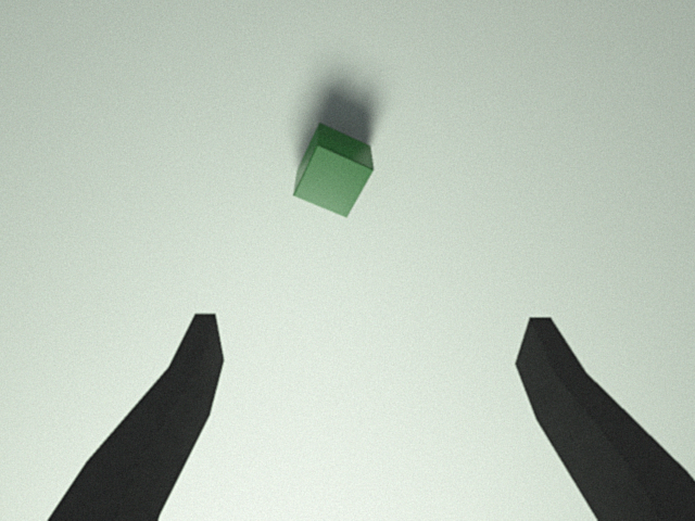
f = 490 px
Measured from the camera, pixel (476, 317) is 33.5 cm away.
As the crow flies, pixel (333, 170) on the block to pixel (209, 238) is 10 cm.
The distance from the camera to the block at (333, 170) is 23.7 cm.
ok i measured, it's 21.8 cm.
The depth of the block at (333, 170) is 21.8 cm.
